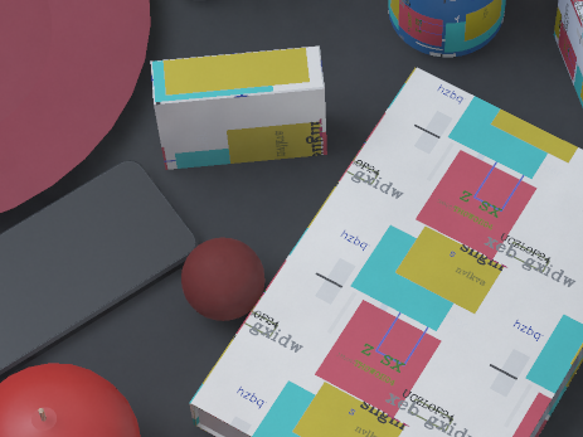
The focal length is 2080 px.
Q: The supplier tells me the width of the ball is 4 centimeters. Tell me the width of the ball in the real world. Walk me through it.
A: Real size = 4.0 cm (your figure)
So the width is 4.0 cm.
